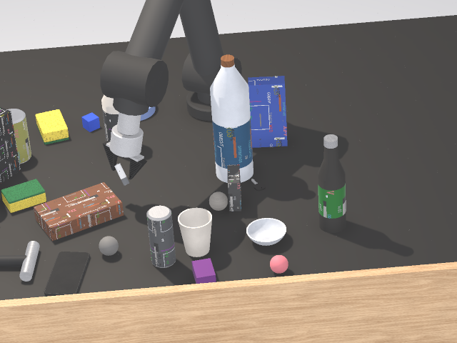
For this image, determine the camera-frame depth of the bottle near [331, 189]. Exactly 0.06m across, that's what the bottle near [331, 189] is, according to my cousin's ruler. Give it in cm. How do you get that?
True size ≈ 6.0 cm (your figure)
Edge pixels: (318, 183), (345, 183)
Size in the image = 345 − 318 = 27 px
Focal length ≈ 1540 px
Distance = focal length × true size / size in the image = 1540 × 6.0 / 27 = 342.2 cm
